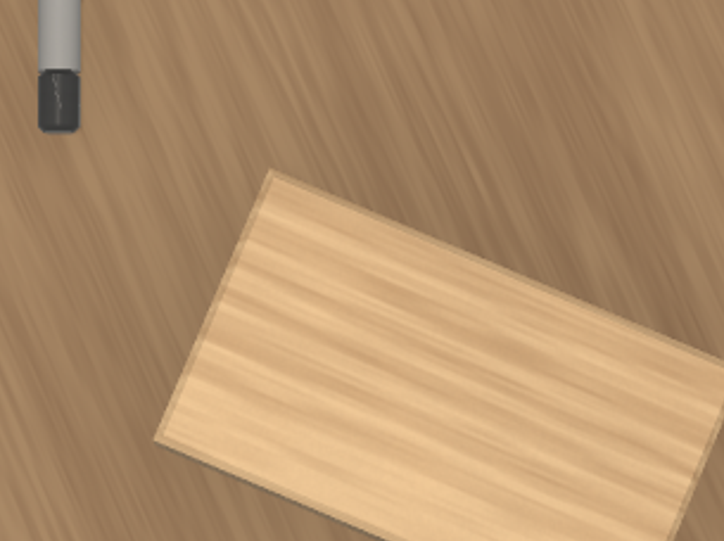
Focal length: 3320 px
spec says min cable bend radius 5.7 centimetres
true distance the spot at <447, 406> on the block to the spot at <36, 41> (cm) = 11
